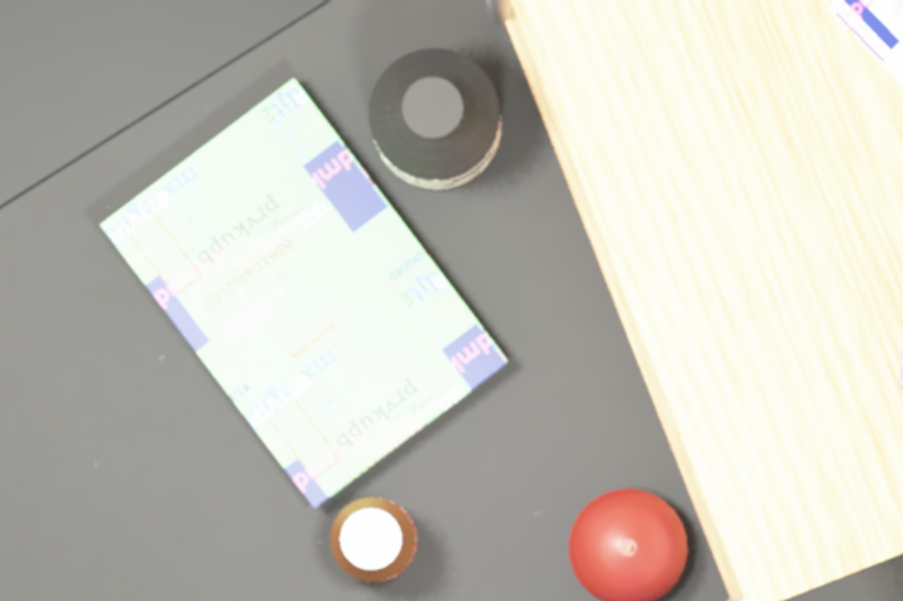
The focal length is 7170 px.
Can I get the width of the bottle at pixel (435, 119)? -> Approx. 0.06 m.
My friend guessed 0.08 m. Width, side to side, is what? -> Approx. 0.06 m.
